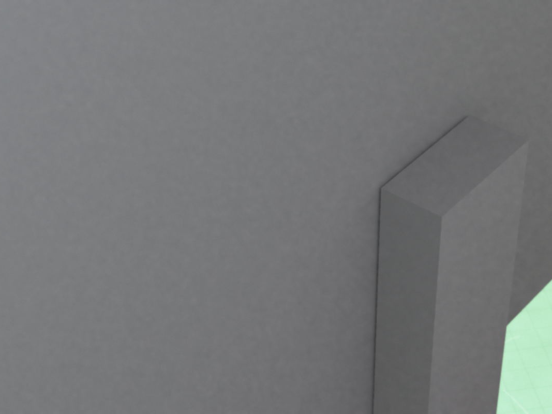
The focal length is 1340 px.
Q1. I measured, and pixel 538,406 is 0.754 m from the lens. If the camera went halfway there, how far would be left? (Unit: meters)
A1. 0.377 m

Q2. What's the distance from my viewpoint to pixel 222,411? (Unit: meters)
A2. 0.436 m

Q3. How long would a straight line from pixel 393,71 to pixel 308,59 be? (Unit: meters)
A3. 0.052 m

